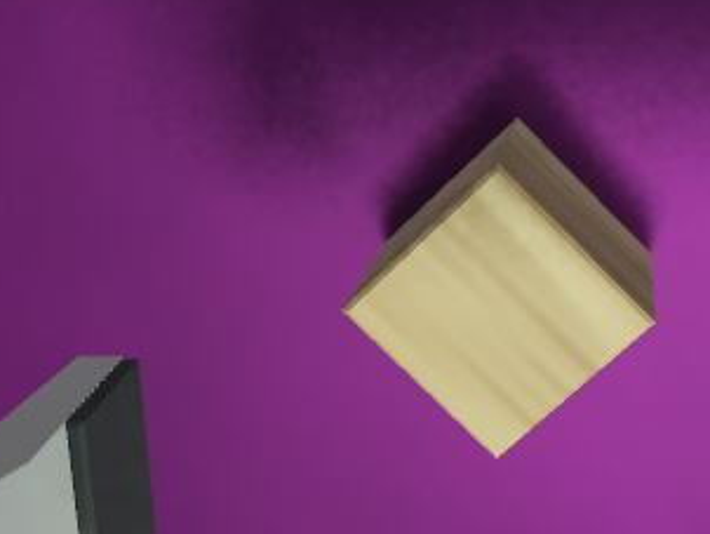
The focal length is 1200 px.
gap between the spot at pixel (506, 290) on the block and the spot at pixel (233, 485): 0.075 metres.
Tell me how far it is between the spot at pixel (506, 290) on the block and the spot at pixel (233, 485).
0.075 metres

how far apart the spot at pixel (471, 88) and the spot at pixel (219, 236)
0.048 metres

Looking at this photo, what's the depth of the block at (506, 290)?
0.158 metres

